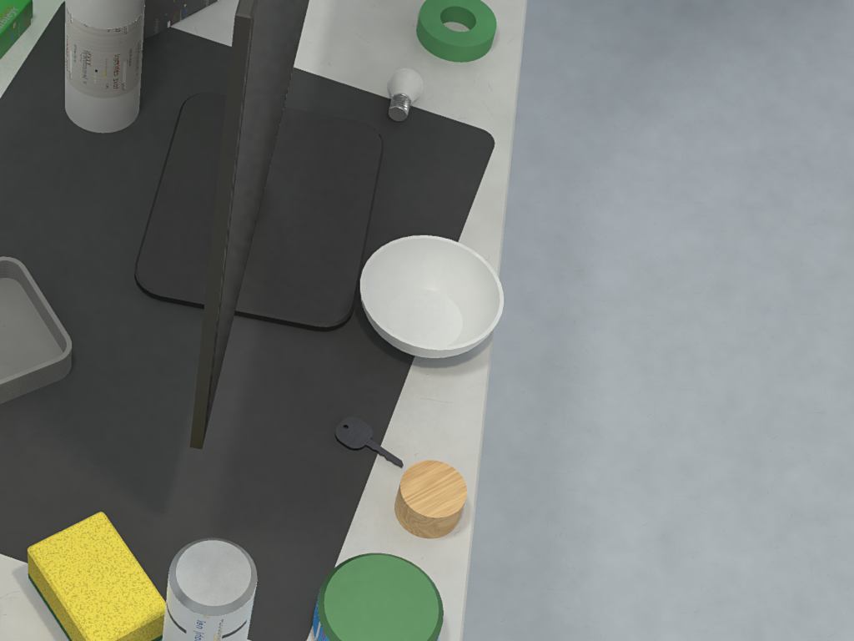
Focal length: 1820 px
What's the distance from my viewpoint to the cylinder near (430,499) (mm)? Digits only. 1274
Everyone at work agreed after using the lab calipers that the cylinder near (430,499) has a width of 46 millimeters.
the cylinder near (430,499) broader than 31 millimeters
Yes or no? yes
